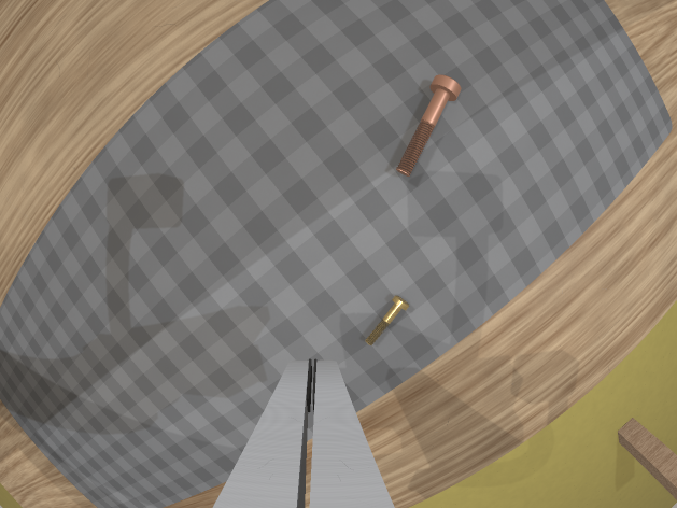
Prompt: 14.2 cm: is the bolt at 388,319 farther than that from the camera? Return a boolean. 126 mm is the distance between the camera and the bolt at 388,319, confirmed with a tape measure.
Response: false

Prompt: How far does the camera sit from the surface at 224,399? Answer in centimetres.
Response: 13.8 cm

